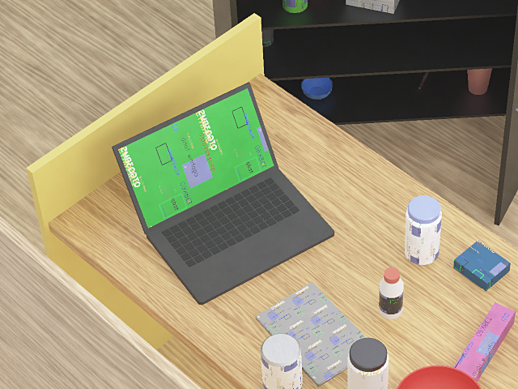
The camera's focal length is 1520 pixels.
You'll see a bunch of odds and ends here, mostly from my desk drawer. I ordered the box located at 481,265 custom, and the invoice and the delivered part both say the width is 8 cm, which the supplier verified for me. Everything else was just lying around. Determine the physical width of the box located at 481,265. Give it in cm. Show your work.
True size ≈ 8.0 cm (your figure)
There's nothing to calculate: the width is 8.0 cm.
